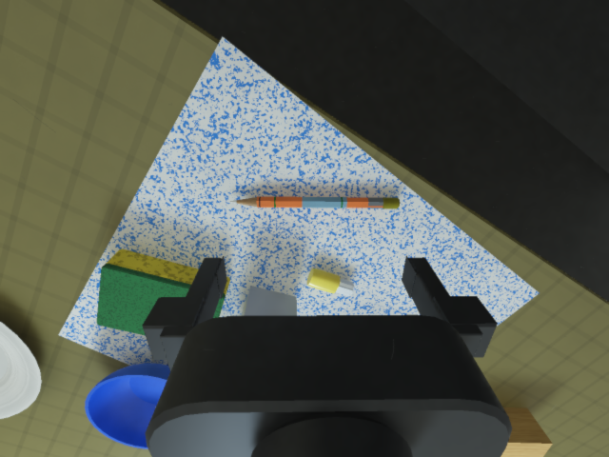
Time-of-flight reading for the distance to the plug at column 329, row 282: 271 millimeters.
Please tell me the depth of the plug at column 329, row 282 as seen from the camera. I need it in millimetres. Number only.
271
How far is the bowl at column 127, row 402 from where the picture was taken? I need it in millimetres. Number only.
335
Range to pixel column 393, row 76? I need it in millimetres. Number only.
911
